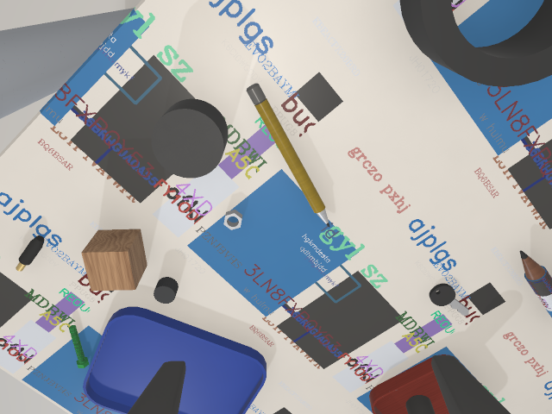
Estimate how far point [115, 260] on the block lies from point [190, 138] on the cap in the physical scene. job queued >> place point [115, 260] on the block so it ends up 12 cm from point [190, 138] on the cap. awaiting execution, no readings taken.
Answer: 10.8 cm
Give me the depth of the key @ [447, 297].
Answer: 37.9 cm
